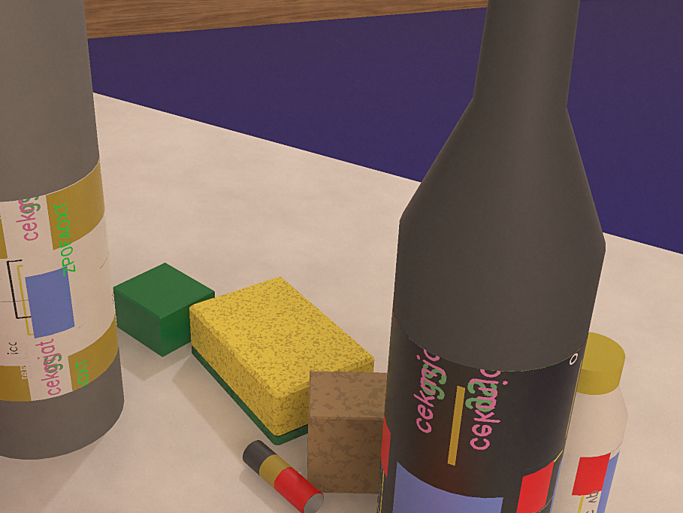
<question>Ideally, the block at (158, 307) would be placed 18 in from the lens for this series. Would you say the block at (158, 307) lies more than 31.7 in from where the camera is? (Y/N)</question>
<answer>N.</answer>
